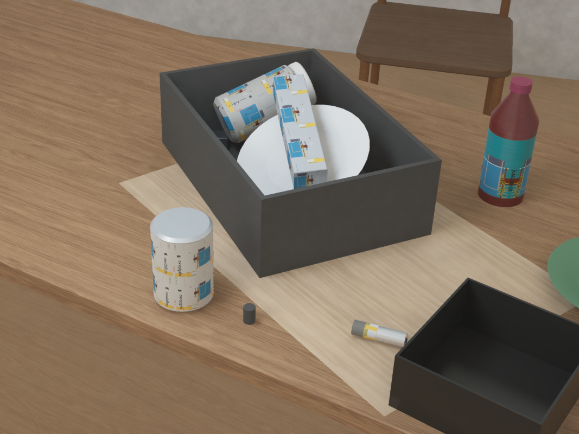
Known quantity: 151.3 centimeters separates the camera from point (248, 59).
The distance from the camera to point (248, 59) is 151.3 centimeters.
